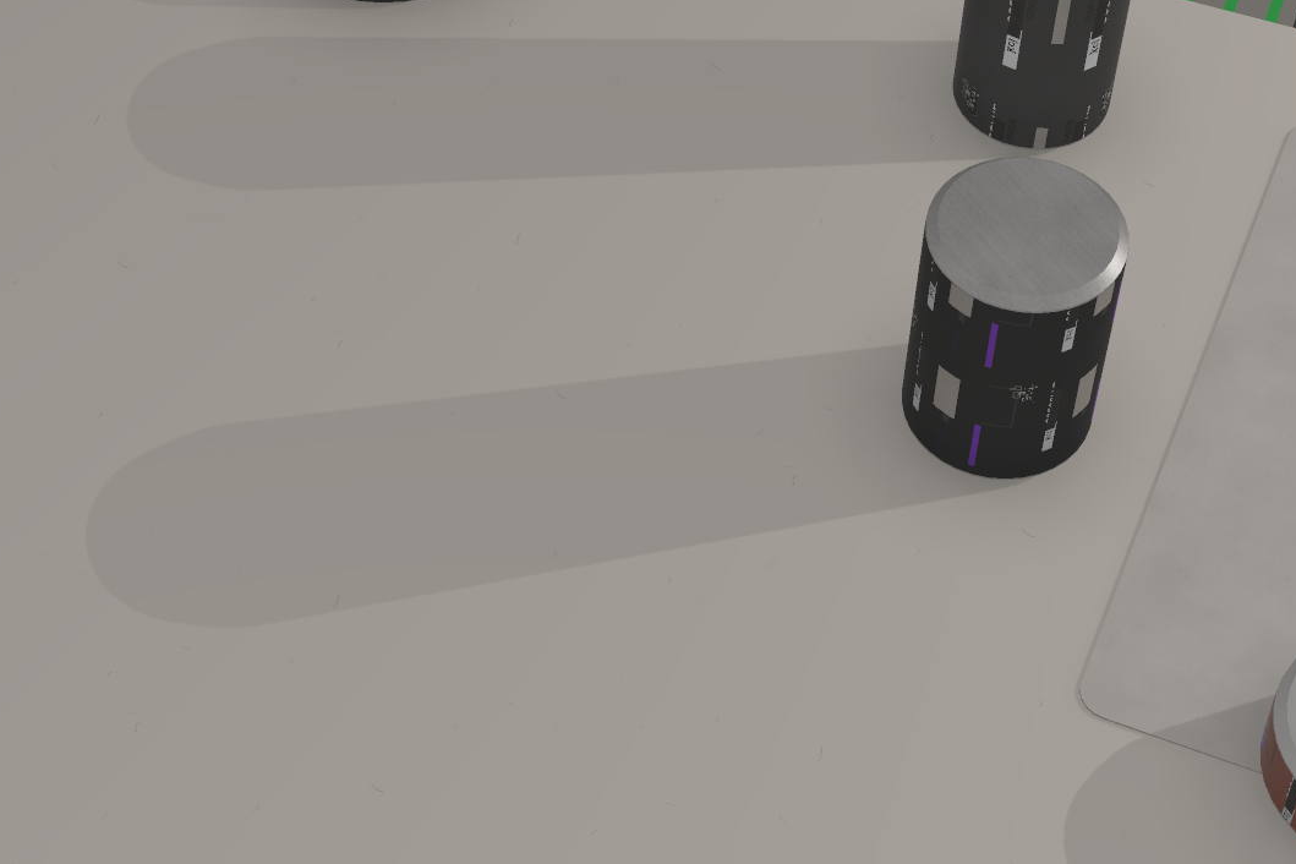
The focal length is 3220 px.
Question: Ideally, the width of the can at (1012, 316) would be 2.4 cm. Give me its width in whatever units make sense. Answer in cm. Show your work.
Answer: Distance ≈ 118.5 cm
Endpoints: (915, 298), (1109, 337)
Span in the image = sqrt((1109 - 915)^2 + (337 - 298)^2) = 198 px
True span = distance * span in the image / focal length = 118.5 * 198 / 3220 = 7.3 cm
